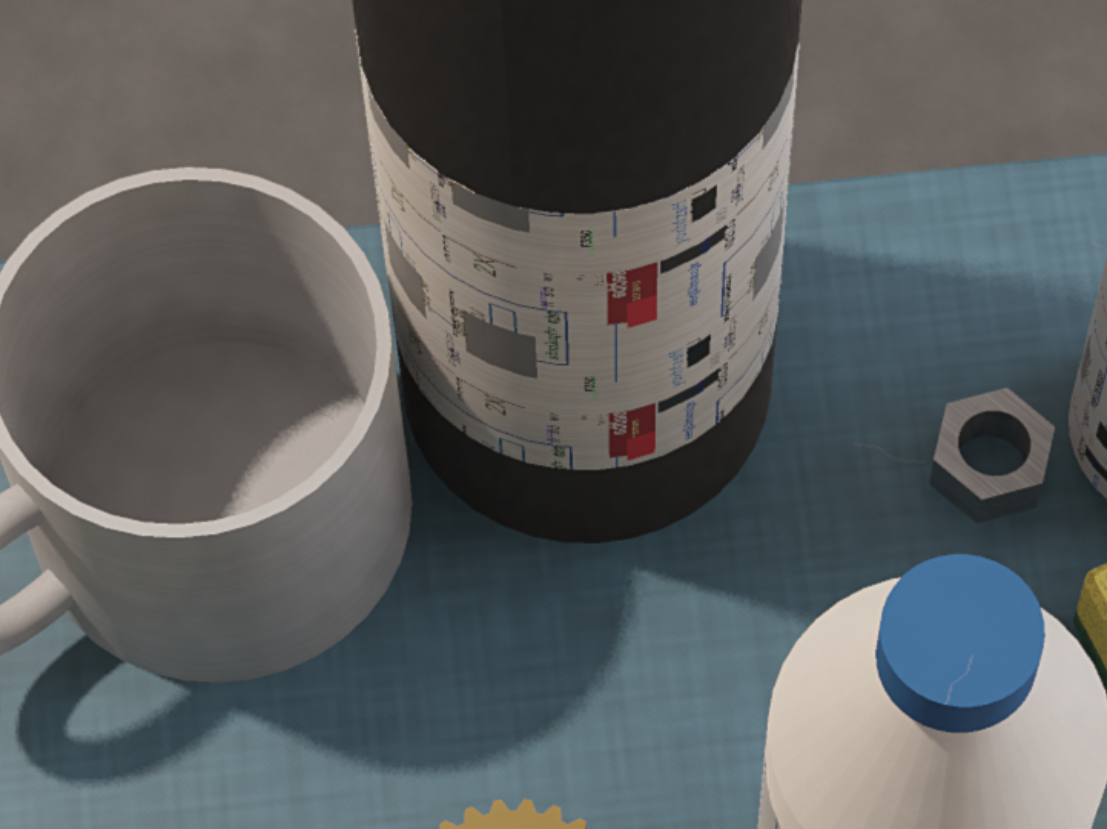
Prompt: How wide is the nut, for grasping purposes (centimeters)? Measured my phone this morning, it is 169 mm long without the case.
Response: 2.5

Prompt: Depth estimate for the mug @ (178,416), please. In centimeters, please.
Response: 85.6

